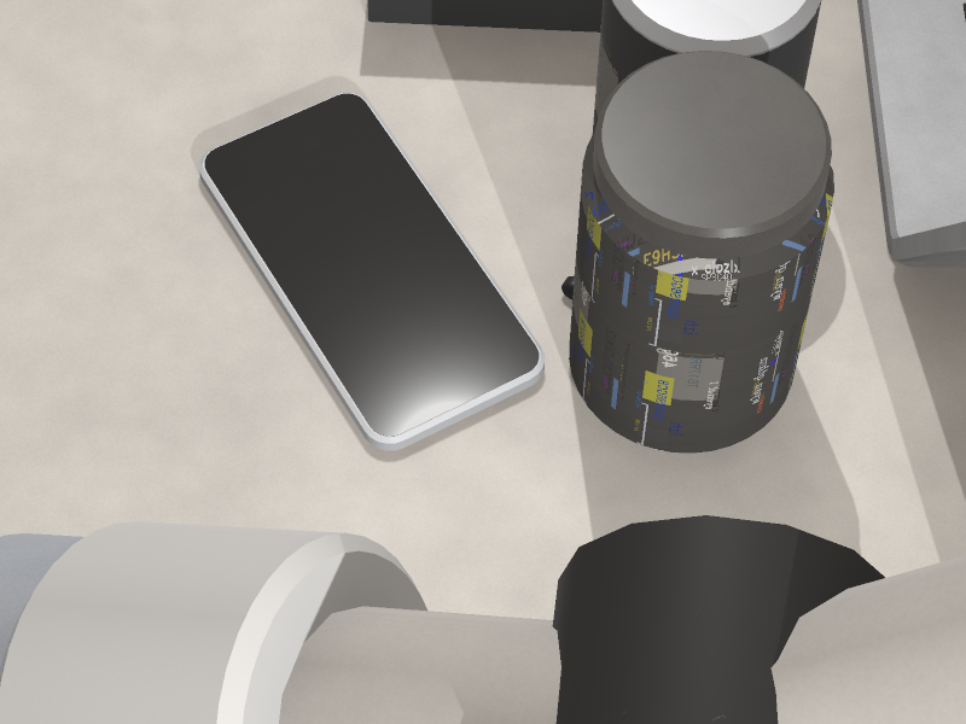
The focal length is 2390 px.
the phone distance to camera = 0.86 m.
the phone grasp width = 0.072 m.
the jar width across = 0.077 m.
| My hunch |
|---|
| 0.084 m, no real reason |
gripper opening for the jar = 0.077 m.
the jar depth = 0.727 m.
